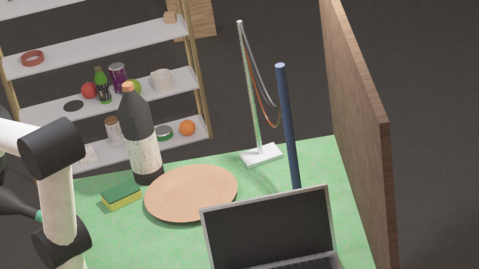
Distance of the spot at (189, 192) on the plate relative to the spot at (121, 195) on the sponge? 0.6 ft
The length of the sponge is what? 0.3 ft
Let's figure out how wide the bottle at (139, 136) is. 0.3 ft
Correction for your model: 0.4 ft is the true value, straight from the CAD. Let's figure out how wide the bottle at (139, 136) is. 0.4 ft
